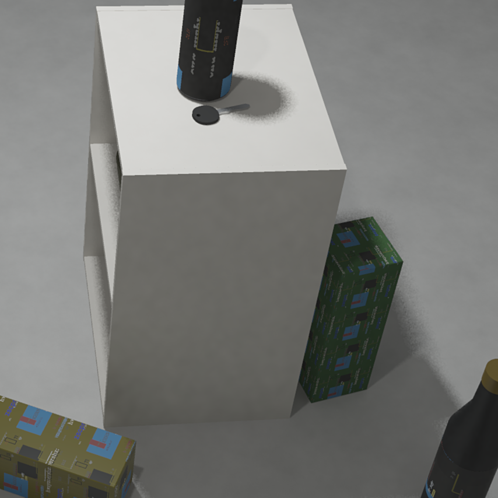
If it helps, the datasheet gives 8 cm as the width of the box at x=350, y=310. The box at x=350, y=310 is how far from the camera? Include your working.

True size = 8.0 cm (as stated)
Edges: (316, 304), (386, 320)
Apparent size = sqrt((386 - 316)^2 + (320 - 304)^2) = 72 px
Focal length: about 1360 px
Depth = focal length * true size / apparent size = 1360 * 8.0 / 72 = 151.1 cm
